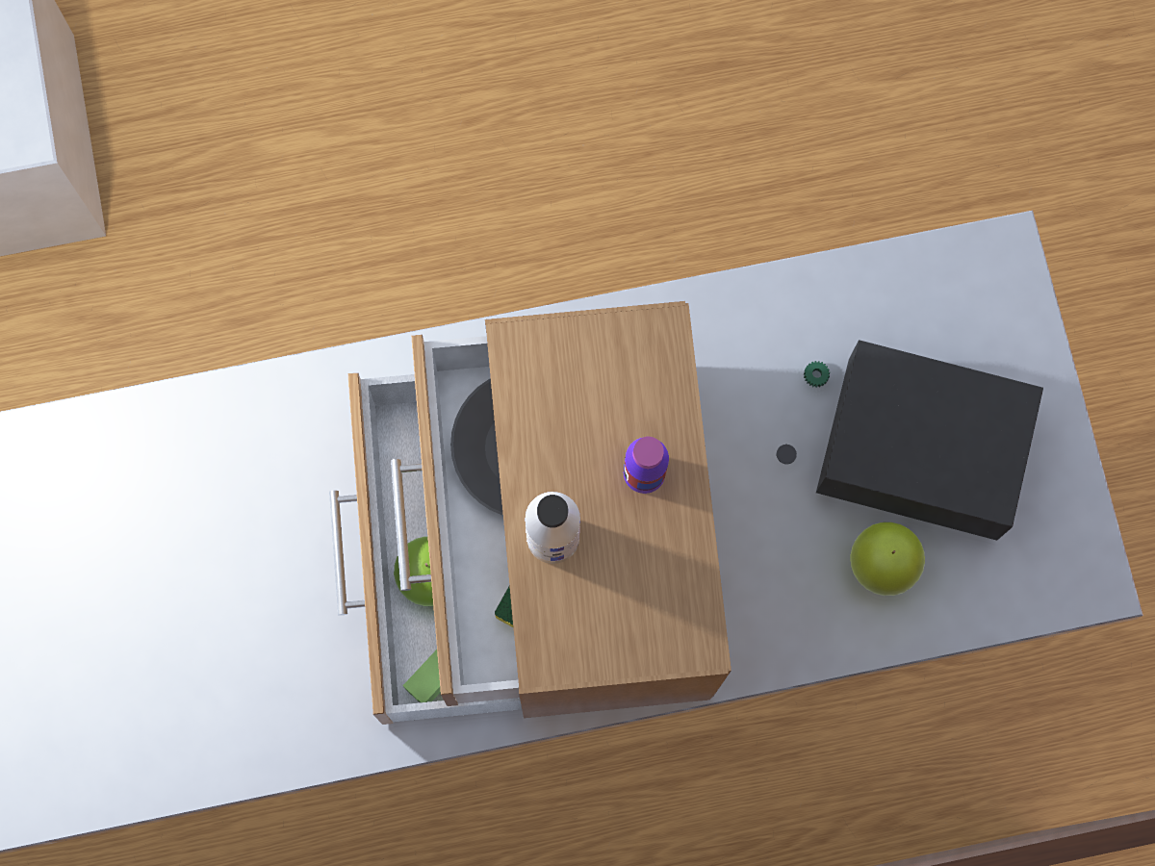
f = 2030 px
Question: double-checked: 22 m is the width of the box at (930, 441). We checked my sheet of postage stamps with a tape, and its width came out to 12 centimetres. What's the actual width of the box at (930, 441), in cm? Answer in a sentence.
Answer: It looks closer to 22 centimetres, so I'd double-check that 22 m.

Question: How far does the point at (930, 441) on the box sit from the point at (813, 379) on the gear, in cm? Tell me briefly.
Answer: Somewhere around 17 centimetres.

